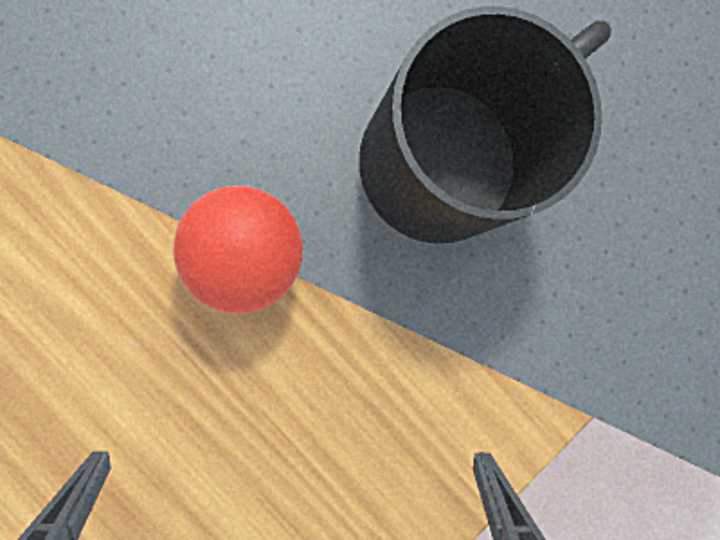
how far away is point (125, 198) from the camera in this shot 0.318 m
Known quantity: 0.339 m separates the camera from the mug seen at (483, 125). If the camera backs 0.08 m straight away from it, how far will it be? 0.419 m
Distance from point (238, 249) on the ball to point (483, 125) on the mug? 0.147 m
